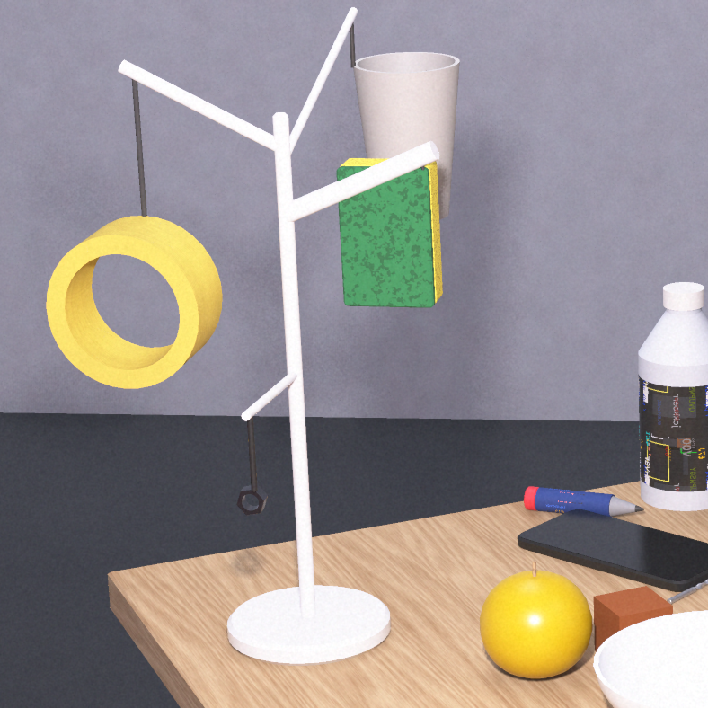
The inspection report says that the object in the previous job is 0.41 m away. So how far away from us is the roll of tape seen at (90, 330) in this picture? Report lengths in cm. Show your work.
Real size ≈ 11.1 cm
Edges: (64, 354), (205, 250)
Size in the image = √((205 − 64)² + (354 − 250)²) = 175 px
Focal length ≈ 2720 px
Distance from the camera = focal length × real size ÷ size in the image = 2720 × 11.1 ÷ 175 = 172.5 cm
